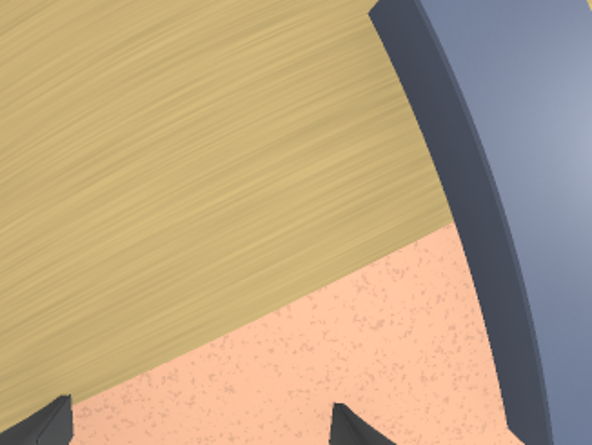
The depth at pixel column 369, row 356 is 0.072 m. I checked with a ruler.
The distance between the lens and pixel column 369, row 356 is 0.072 m.
